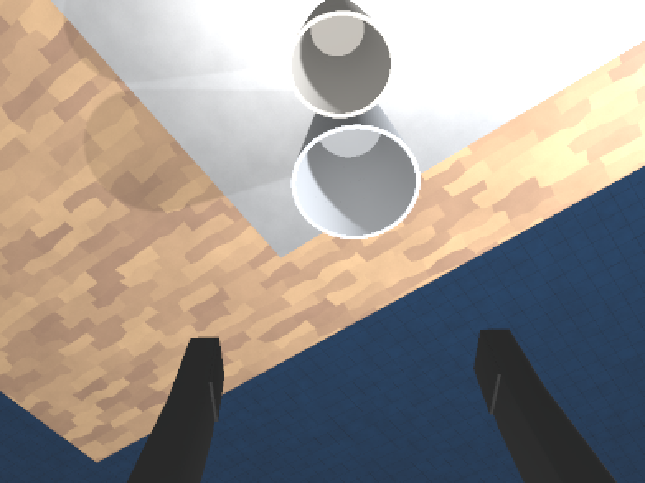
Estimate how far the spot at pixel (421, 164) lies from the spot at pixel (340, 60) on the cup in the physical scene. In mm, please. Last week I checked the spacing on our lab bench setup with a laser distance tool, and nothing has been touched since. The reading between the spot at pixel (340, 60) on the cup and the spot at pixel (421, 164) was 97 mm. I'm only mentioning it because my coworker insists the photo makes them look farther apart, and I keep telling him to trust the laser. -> Straight-line distance, the spot at pixel (340, 60) on the cup to the spot at pixel (421, 164): 97 millimetres.
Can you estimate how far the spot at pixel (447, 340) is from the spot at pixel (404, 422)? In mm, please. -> The straight-line distance between the spot at pixel (404, 422) and the spot at pixel (447, 340) is 302 millimetres.
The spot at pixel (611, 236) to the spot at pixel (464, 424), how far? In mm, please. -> The distance from the spot at pixel (611, 236) to the spot at pixel (464, 424) is 640 millimetres.
